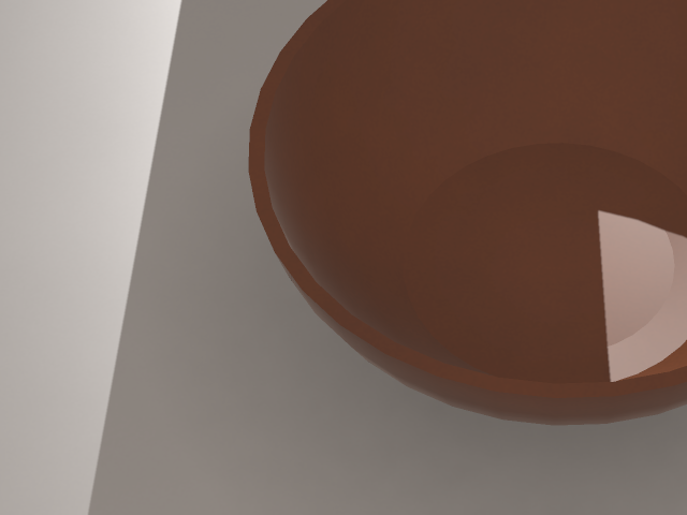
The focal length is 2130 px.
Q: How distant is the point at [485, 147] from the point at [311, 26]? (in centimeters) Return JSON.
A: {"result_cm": 4.9}
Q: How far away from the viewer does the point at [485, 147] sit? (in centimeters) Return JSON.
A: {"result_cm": 44.3}
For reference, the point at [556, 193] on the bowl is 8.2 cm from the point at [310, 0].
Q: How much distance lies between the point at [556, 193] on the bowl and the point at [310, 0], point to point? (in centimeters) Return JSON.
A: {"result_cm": 8.2}
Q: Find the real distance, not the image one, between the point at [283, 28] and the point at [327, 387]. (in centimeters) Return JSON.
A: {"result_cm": 10}
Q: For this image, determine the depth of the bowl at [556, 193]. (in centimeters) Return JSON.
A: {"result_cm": 43.8}
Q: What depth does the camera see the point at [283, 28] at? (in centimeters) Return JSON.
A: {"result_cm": 47.8}
